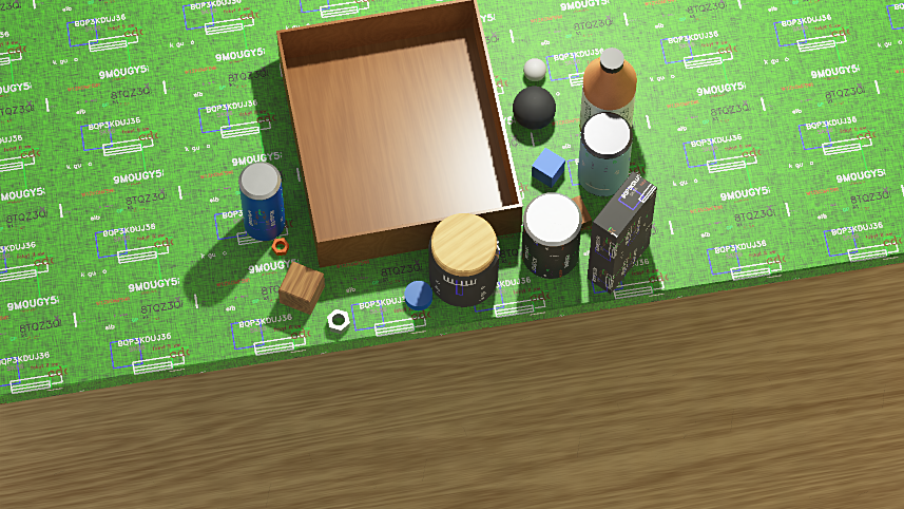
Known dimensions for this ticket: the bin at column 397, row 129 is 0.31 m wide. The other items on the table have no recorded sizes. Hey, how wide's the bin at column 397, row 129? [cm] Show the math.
Physical size: about 31.0 cm (your figure)
No estimate is needed, so the answer is 31.0 cm.
